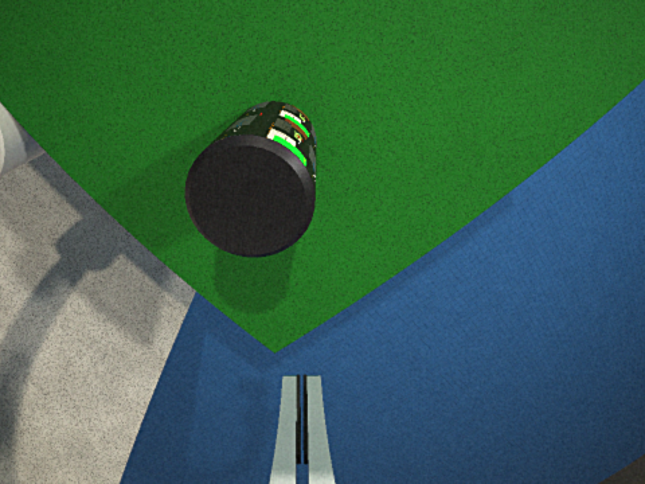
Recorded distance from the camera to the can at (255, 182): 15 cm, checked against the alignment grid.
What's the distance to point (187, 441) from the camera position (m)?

1.584 meters

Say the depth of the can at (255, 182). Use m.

0.15 meters

